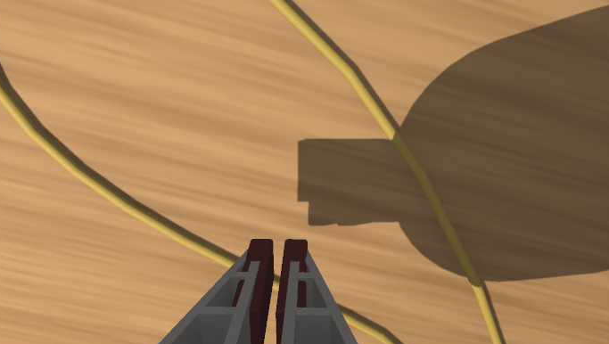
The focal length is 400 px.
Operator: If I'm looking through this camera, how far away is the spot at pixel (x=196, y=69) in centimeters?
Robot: 13.8
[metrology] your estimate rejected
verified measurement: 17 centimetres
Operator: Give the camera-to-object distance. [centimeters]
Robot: 17
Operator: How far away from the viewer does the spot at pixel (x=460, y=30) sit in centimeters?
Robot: 16.3
